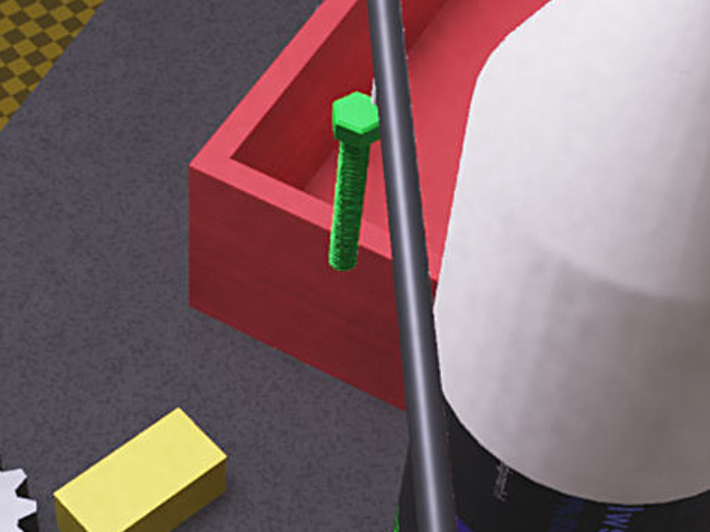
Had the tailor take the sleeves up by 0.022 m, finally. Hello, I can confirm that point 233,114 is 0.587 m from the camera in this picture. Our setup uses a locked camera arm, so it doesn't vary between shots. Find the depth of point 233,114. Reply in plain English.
It's 0.587 m away.

